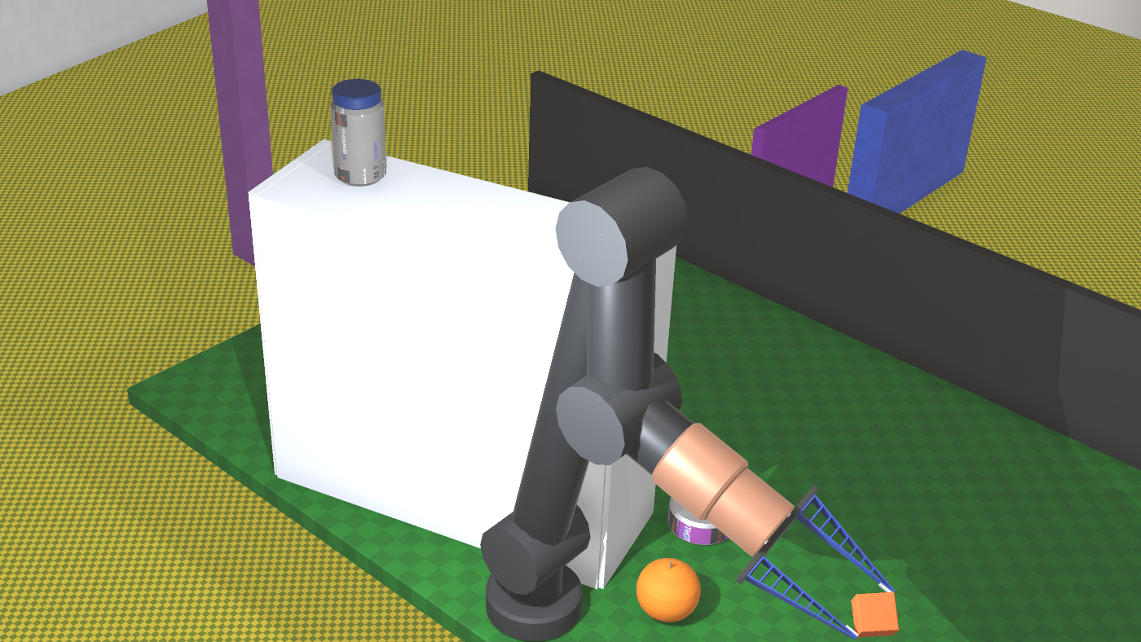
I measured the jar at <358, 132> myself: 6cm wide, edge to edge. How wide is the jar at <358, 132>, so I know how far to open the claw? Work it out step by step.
Physical span = 6.0 cm (your figure)
Answer: 6.0 cm
